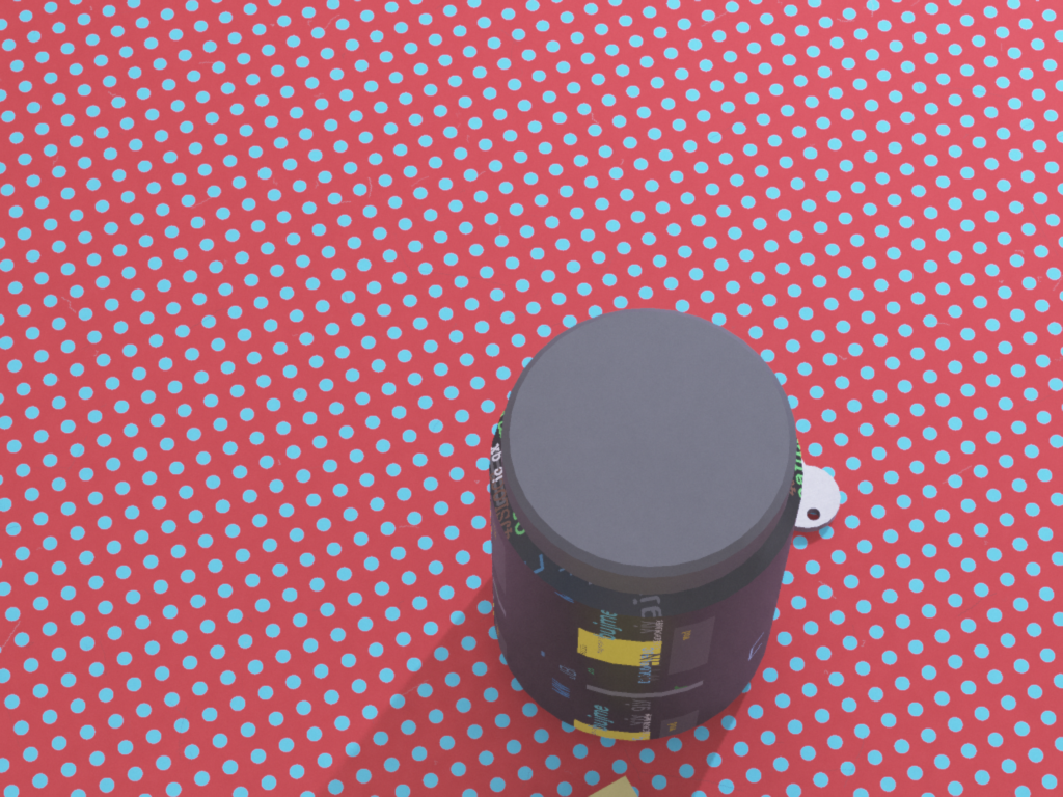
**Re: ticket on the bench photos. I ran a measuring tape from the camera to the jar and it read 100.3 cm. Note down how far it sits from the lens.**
Measured from the camera, the jar is 100.3 cm away.

